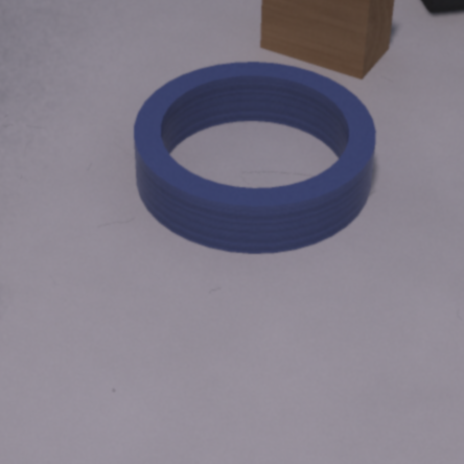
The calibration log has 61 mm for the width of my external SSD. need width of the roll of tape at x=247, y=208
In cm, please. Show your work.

Distance ≈ 46.8 cm
Edges: (135, 157), (373, 157)
Apparent span = 373 - 135 = 238 px
Focal length ≈ 1190 px
Actual span = distance * apparent span / focal length = 46.8 * 238 / 1190 = 9.4 cm
